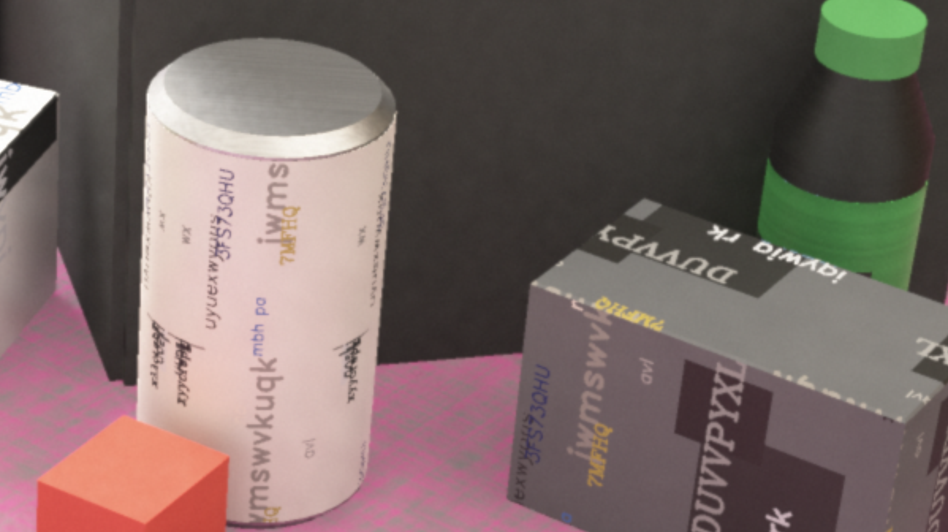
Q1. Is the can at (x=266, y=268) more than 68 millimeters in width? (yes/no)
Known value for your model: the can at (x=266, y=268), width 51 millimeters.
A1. No.

